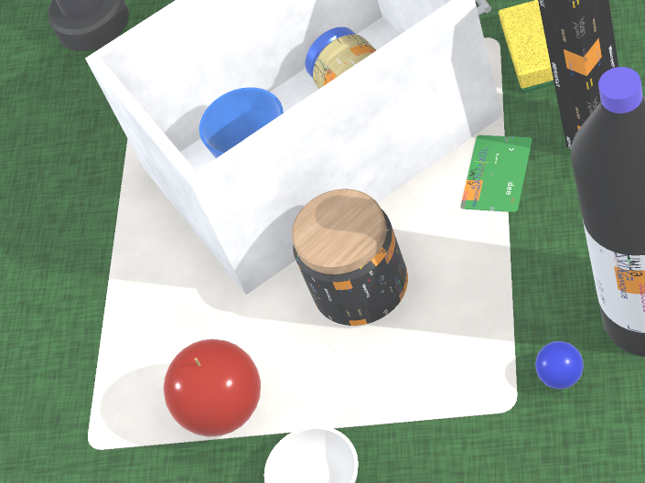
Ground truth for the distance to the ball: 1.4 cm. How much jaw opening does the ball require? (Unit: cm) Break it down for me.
1.4 cm can't be right, so I'll go by the picture.
Depth ≈ 135.1 cm
Opposite edges: (535, 364), (583, 364)
Span in the image = 583 − 535 = 48 px
Focal length ≈ 1630 px
True span = depth × span in the image ÷ focal length = 135.1 × 48 ÷ 1630 = 4.0 cm
